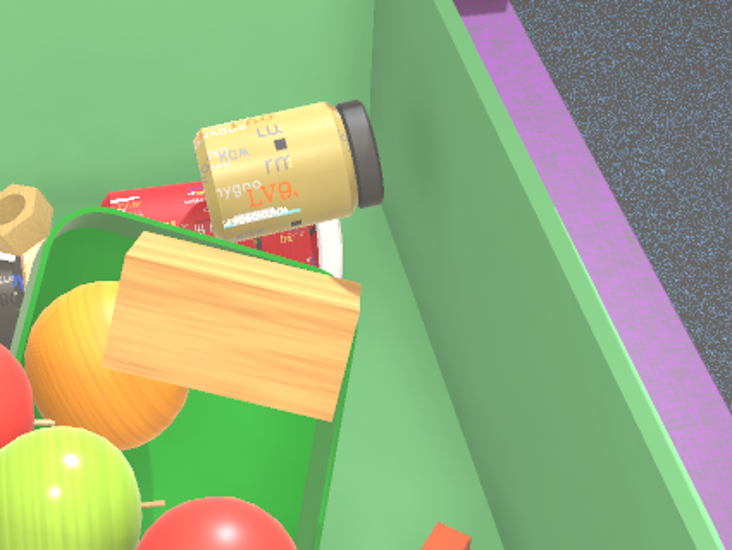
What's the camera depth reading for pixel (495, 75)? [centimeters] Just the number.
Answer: 106.4
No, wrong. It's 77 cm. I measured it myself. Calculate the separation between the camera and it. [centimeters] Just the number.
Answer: 77
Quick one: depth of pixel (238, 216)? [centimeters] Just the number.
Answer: 55.2
